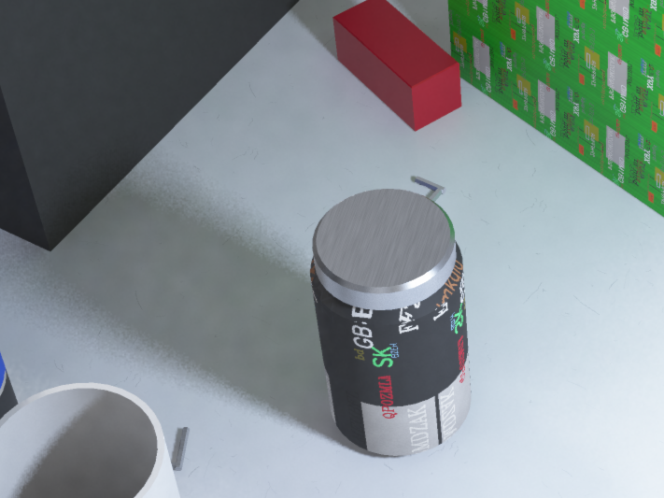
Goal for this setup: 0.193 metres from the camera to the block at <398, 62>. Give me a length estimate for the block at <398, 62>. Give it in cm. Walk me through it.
Depth ≈ 106.0 cm
Edge pixels: (344, 11), (451, 111)
Size in the image = √((451 − 344)² + (111 − 11)²) = 146 px
Focal length ≈ 1850 px
True size = depth × size in the image / focal length = 106.0 × 146 / 1850 = 8.4 cm
